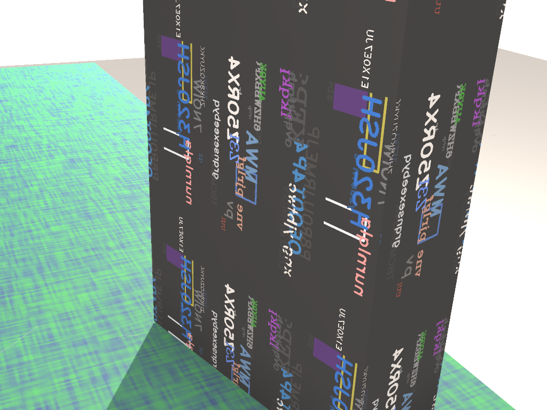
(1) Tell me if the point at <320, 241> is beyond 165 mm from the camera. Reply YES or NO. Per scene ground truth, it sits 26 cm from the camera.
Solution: YES
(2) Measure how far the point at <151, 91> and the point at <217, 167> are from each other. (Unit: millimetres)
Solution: I get 56 mm.
